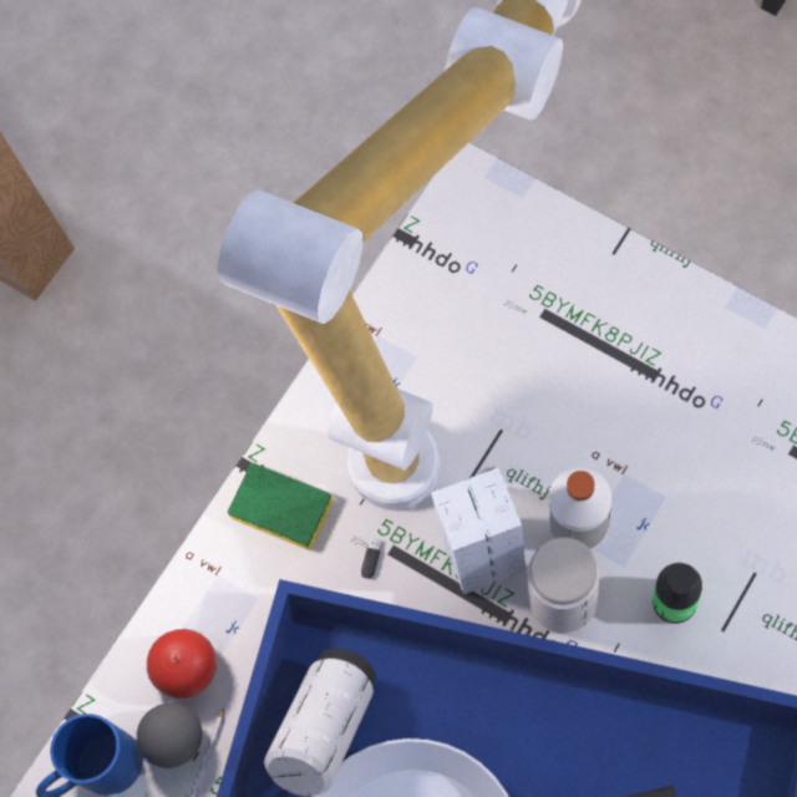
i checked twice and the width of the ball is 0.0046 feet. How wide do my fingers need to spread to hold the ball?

I think there's been a mix-up: it looks like 0.2 feet, not 0.0046 feet.

